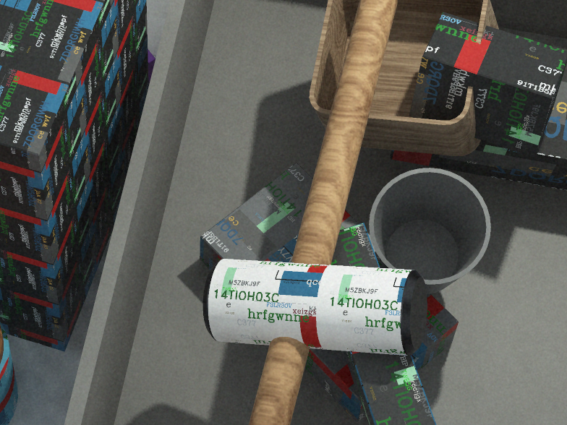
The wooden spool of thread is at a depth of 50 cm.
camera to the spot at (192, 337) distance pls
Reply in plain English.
Roughly 131.8 cm.
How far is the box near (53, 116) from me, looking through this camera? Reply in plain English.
I'd estimate 107.7 cm.
